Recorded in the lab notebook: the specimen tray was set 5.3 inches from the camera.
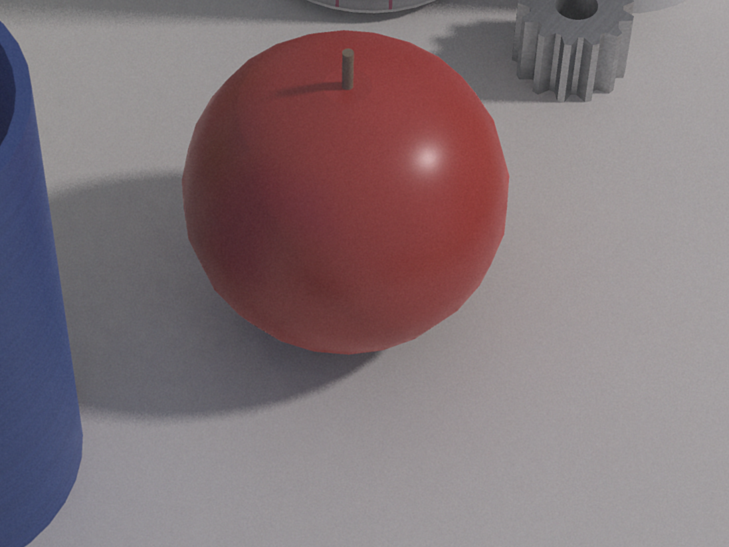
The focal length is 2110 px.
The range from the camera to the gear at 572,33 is 21 inches.
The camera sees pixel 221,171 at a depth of 18 inches.
